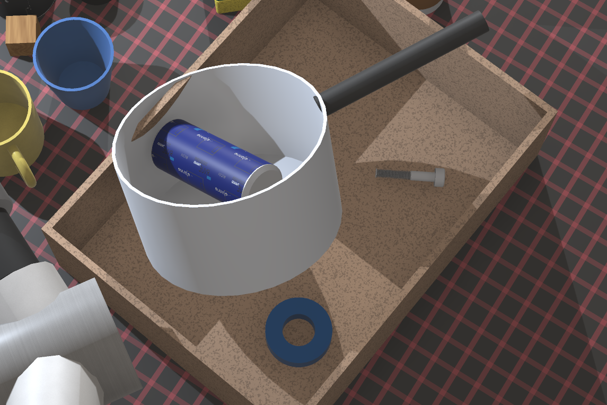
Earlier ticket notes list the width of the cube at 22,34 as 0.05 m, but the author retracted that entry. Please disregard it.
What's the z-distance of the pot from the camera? 1.48 m
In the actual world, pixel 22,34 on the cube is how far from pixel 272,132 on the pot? 0.29 m
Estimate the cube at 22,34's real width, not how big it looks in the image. 0.03 m
